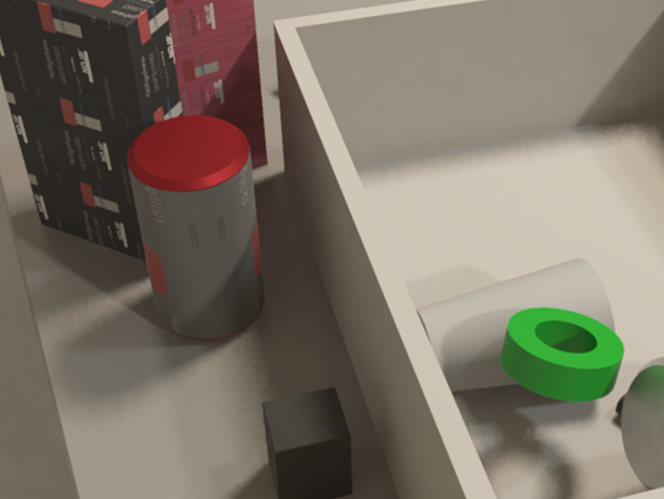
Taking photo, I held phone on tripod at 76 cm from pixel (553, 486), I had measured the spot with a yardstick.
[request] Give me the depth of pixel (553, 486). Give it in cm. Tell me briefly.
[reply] Pixel (553, 486) has a depth from the camera of 76 cm.
